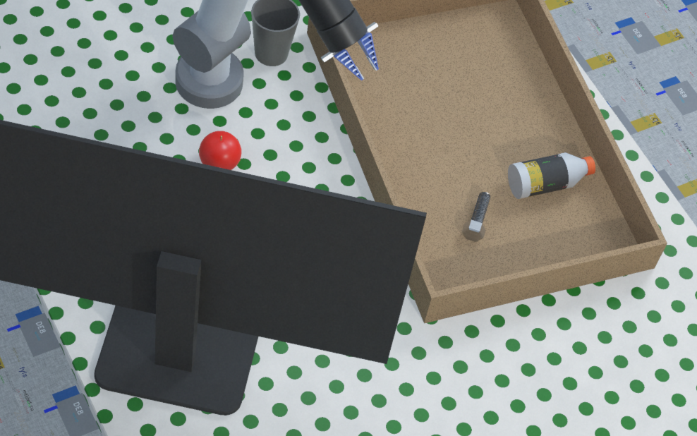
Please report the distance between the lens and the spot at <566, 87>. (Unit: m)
2.71 meters.
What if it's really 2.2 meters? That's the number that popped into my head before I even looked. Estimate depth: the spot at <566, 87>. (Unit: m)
2.71 meters.
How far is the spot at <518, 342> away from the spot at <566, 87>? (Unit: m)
0.51 meters.
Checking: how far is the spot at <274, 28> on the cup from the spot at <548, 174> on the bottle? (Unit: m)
0.53 meters.
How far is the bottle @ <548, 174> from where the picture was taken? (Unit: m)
2.56 meters.
